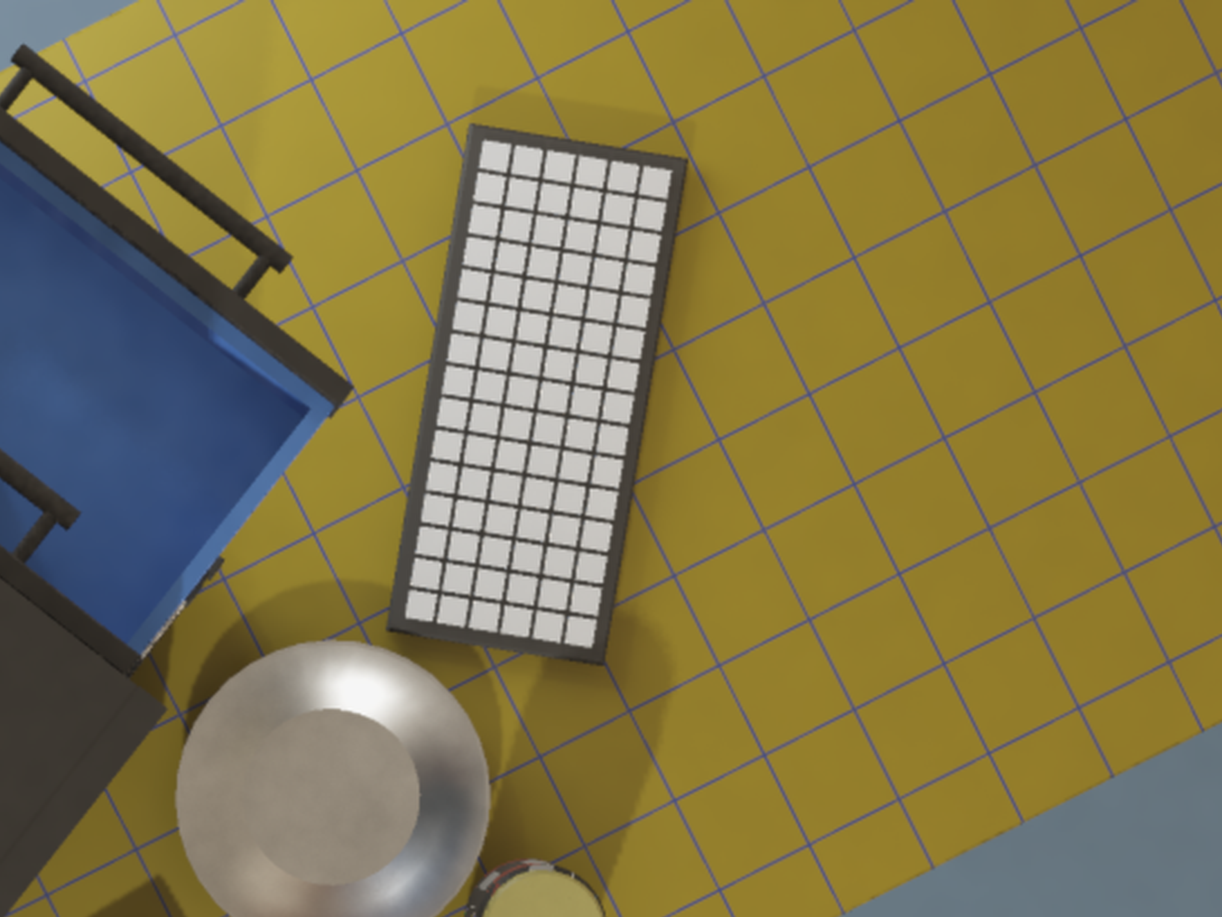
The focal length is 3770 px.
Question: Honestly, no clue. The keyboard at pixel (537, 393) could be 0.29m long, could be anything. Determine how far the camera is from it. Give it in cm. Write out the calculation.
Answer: True span ≈ 29.9 cm
Edges: (494, 646), (578, 142)
Span in the image = √((578 − 494)² + (646 − 142)²) = 511 px
Distance from the camera = focal length × true span ÷ span in the image = 3770 × 29.9 ÷ 511 = 220.6 cm
